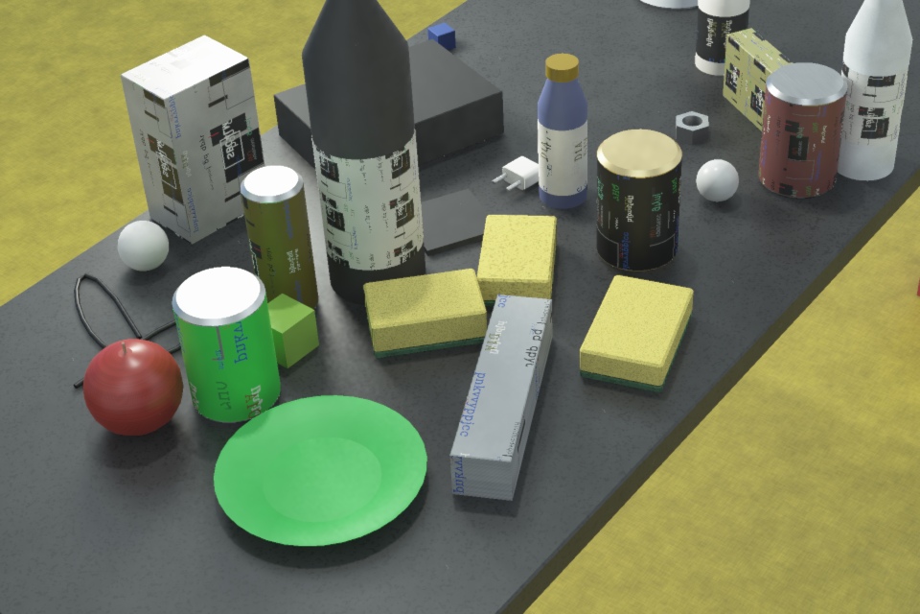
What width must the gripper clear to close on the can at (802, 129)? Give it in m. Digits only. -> 0.07
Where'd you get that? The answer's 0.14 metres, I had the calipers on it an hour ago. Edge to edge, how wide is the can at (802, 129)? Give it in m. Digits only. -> 0.14
